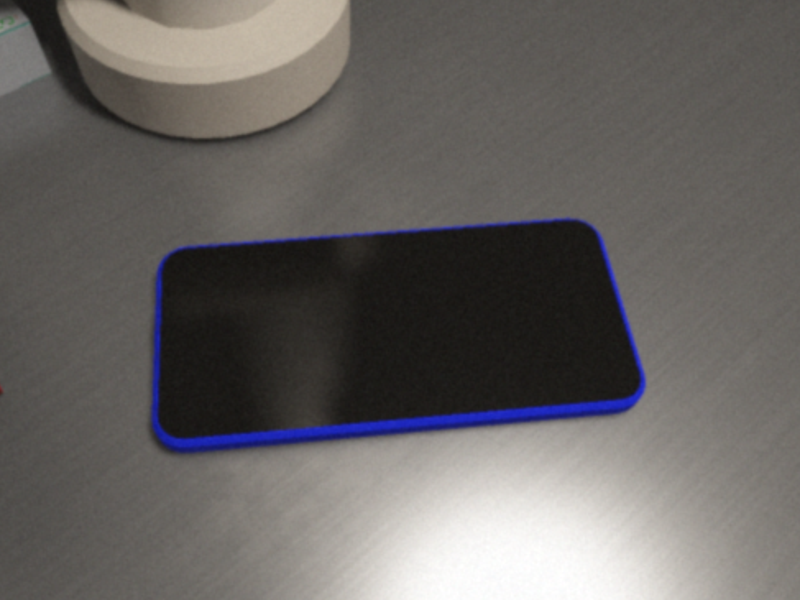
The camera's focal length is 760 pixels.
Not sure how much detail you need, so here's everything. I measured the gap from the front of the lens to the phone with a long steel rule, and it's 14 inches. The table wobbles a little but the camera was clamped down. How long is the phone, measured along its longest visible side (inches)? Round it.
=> 9 inches
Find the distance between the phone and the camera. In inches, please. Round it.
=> 14 inches
